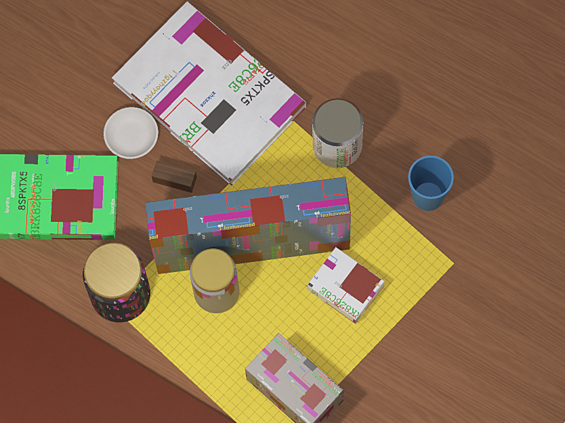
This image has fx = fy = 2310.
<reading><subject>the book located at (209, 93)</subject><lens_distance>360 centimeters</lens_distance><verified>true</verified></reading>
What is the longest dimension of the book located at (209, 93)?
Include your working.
Depth = 360.0 cm (from the question)
Endpoints: (148, 40), (270, 145)
Size in the image = sqrt((270 - 148)^2 + (145 - 40)^2) = 161 px
Physical size = depth * size in the image / focal length = 360.0 * 161 / 2310 = 25.1 cm
